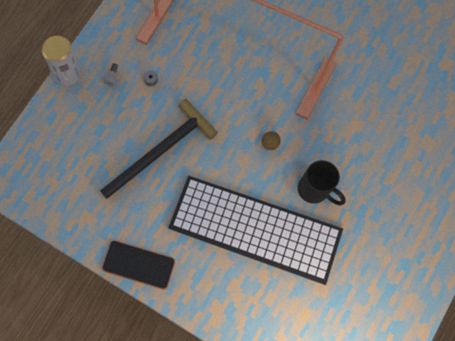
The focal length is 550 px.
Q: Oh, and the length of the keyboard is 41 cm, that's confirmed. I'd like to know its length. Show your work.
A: Real size ≈ 41.0 cm (given)
No estimate is needed, so the answer is 41.0 cm.
